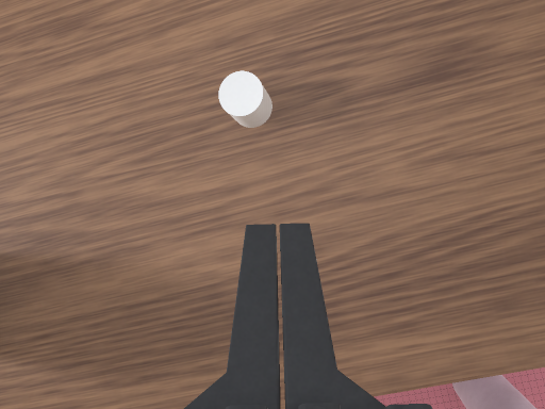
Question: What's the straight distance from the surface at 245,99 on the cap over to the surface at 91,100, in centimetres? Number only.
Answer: 9.3

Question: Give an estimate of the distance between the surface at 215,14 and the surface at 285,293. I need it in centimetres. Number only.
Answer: 18

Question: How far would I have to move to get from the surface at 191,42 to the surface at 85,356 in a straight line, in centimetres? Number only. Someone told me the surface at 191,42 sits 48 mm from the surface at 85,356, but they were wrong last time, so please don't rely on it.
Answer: 17

